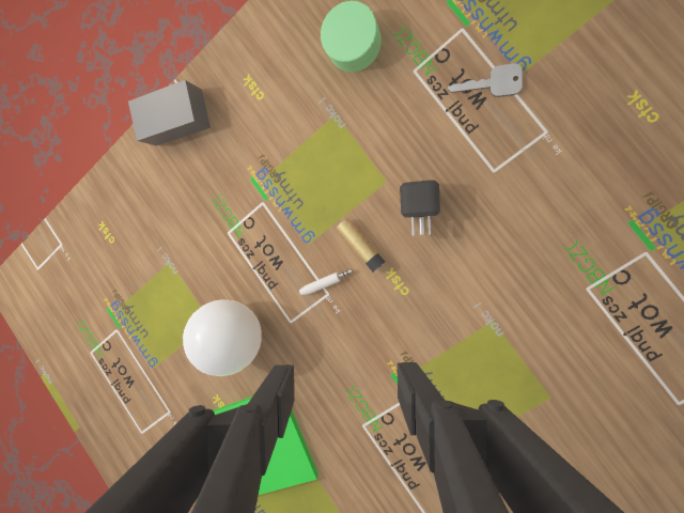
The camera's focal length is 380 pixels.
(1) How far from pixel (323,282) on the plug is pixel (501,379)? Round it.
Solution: Roughly 17 cm in a straight line.
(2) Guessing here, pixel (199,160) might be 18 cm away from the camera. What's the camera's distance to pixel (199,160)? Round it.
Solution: Around 37 cm.
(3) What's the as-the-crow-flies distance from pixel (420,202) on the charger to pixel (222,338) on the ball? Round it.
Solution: Approximately 19 cm.
